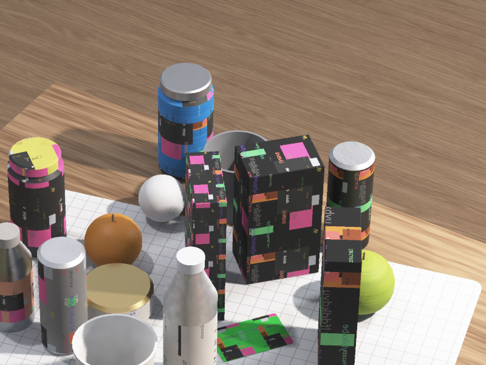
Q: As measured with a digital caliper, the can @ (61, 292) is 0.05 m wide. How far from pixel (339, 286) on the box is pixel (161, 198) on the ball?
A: 0.34 m
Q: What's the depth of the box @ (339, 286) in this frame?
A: 2.22 m
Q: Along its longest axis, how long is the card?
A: 0.08 m
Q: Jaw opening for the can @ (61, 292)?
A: 0.05 m
